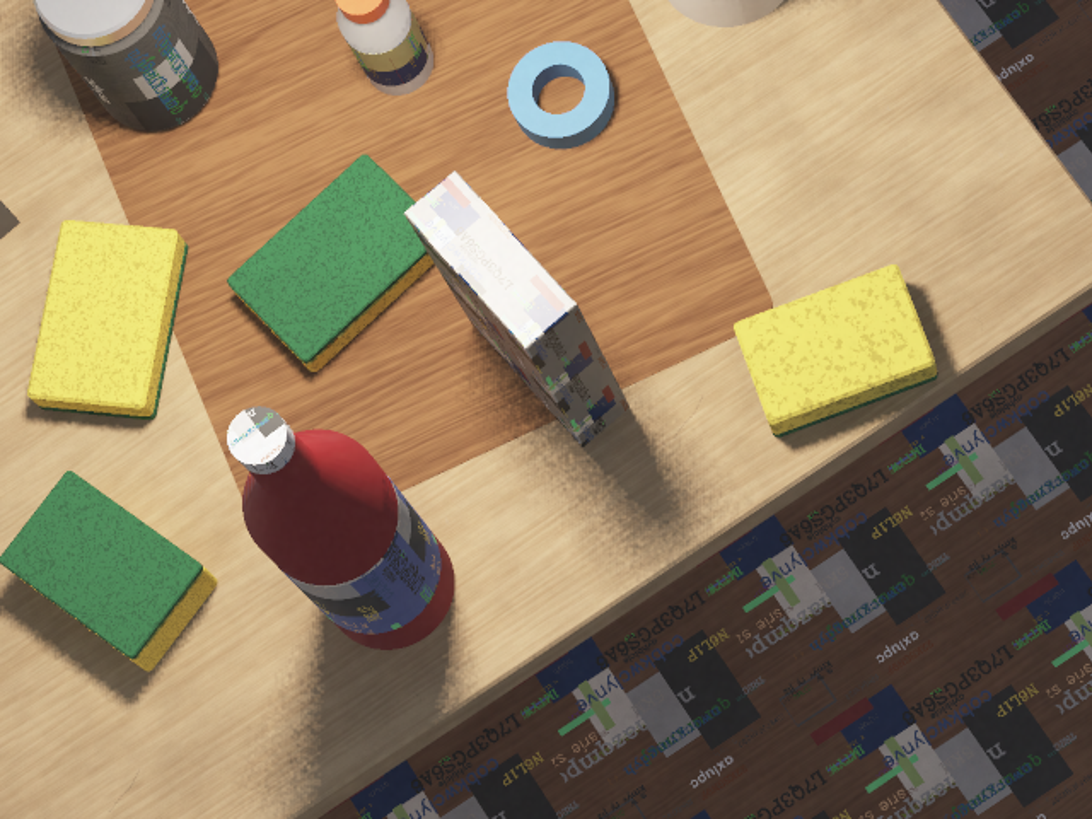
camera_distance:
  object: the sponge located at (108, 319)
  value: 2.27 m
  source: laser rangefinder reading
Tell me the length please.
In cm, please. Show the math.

Depth ≈ 227.0 cm, as given
Edges: (90, 414), (125, 226)
Span in pixels = √((125 - 90)² + (414 - 226)²) = 191 px
Focal length ≈ 3430 px
Real span = depth · span in pixels / focal length = 227.0 · 191 / 3430 = 12.6 cm
